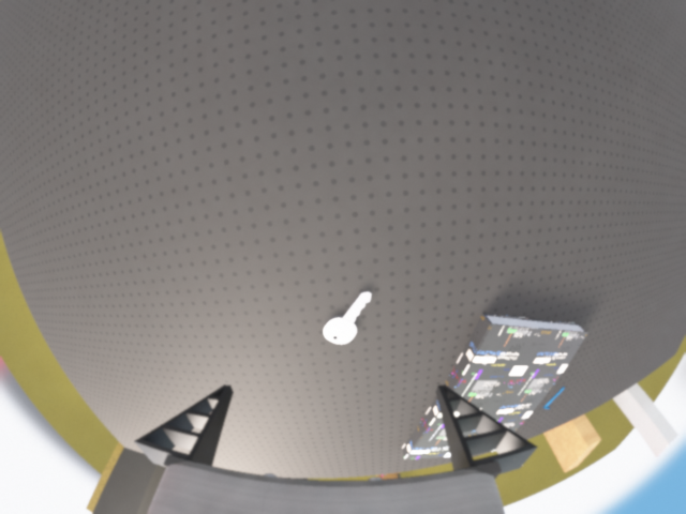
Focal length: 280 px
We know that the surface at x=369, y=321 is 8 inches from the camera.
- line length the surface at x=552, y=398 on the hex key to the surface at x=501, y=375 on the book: 6.2 inches
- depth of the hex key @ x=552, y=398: 10.3 inches
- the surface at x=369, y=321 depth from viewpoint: 8 inches
